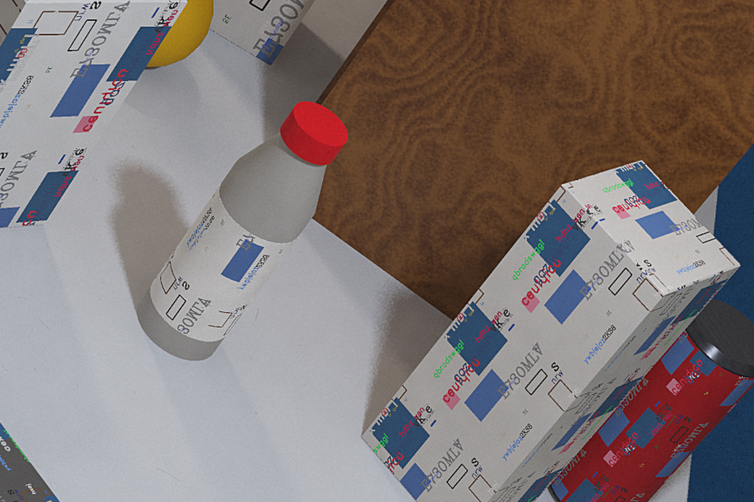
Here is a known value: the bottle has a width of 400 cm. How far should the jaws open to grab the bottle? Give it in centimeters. Roughly 5 cm. The 400 cm figure must have the wrong number or unit.
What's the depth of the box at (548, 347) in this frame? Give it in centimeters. 133 cm.
